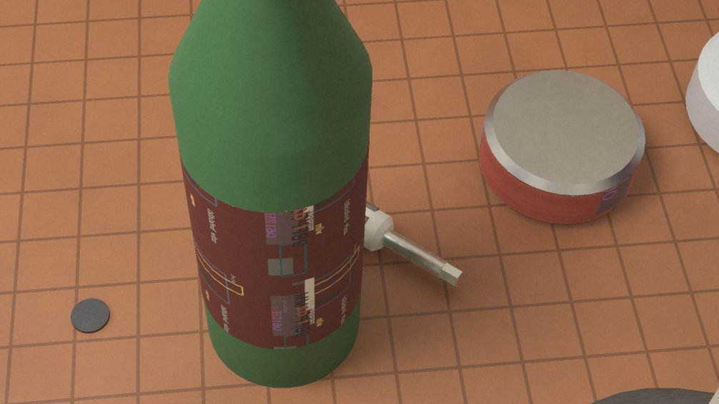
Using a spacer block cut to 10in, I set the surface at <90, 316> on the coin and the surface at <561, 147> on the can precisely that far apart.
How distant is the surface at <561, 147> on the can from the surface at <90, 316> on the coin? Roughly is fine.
Straight line: 10in.

